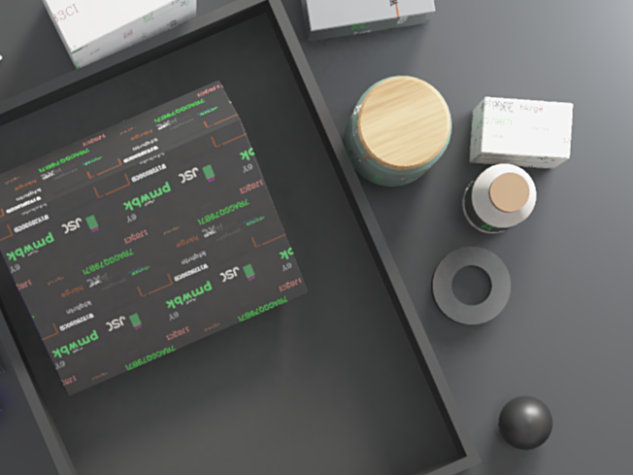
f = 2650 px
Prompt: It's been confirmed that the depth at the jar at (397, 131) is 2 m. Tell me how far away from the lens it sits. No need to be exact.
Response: The range from the camera to the jar at (397, 131) is 2 m.

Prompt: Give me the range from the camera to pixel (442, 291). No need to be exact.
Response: Pixel (442, 291) sits 2.1 m from the camera.

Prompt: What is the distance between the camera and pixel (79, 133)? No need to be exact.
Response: Seen from the camera, pixel (79, 133) lies at a depth of 2.1 m.

